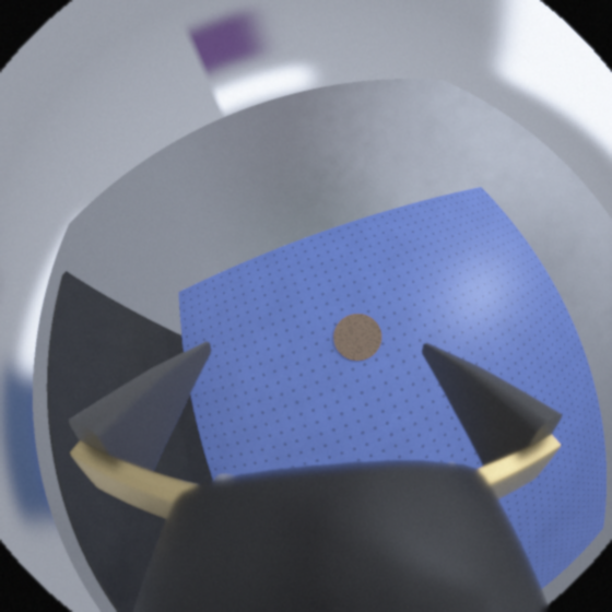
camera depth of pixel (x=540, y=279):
371 millimetres
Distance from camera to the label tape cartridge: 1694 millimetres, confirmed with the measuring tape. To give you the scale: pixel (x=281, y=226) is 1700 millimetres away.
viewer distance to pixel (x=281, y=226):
1700 millimetres
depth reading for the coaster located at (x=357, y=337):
395 millimetres
